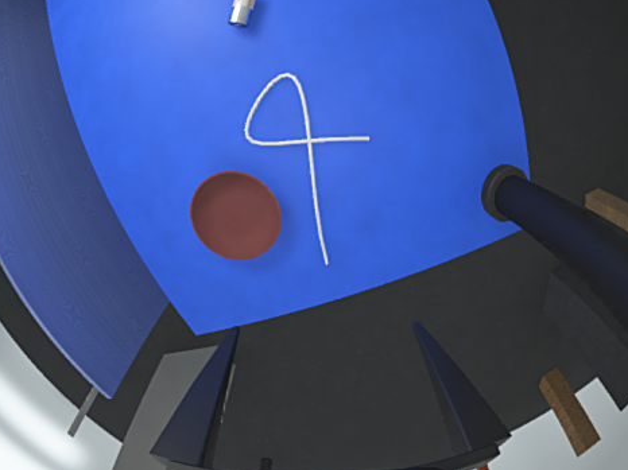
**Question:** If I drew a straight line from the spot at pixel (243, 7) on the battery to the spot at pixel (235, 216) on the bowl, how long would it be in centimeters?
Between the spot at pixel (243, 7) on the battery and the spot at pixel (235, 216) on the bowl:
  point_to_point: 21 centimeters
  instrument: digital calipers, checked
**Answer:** 21 cm

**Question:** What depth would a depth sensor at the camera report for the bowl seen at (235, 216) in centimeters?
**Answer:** ~28.3 cm

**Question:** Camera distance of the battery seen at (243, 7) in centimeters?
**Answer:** ~18 cm

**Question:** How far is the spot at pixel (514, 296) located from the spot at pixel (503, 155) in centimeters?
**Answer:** ~116.3 cm

